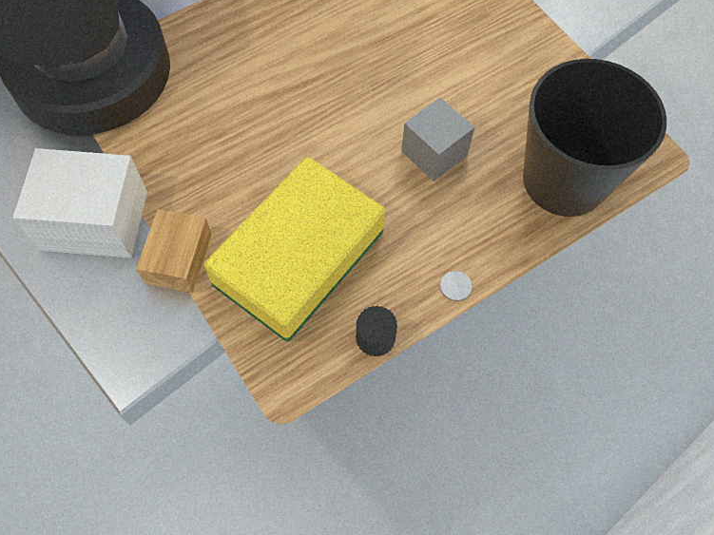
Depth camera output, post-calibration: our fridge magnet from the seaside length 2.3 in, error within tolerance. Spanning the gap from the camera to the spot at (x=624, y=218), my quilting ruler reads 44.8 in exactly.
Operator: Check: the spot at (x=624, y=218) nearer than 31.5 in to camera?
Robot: No.
